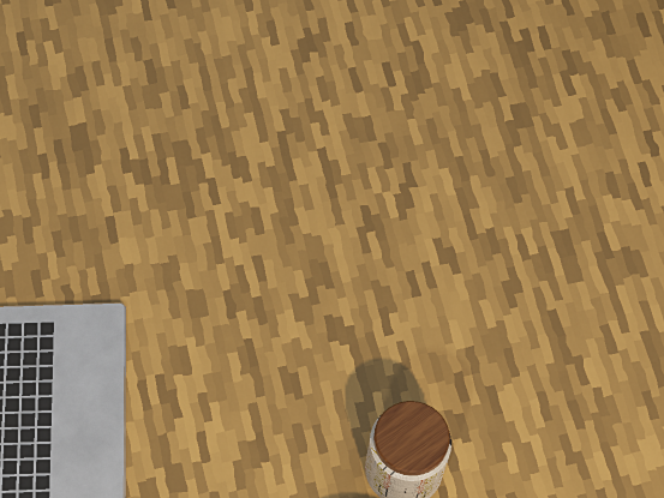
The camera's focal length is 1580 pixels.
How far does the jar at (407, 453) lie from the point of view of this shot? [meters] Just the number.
1.69

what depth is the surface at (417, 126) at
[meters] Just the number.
2.01

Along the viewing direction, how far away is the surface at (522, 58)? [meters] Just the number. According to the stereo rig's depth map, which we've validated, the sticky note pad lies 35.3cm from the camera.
2.06

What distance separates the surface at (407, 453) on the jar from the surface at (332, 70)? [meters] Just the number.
0.58

